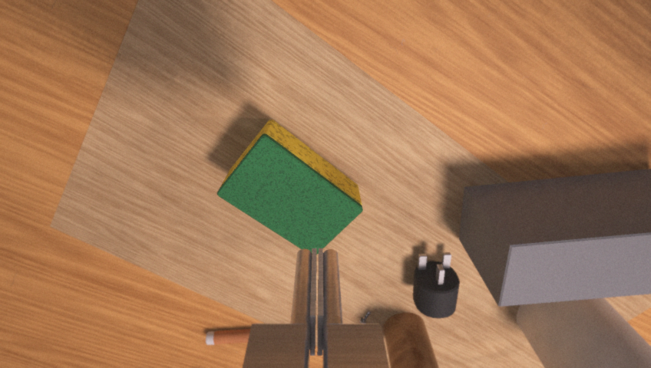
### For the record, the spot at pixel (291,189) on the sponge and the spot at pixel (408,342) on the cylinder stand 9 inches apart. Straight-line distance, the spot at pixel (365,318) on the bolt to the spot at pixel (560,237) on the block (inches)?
Roughly 9.2 inches.

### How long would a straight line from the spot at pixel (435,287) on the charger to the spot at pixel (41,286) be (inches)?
Roughly 17.1 inches.

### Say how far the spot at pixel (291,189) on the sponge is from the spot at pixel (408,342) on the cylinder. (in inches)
9 inches.

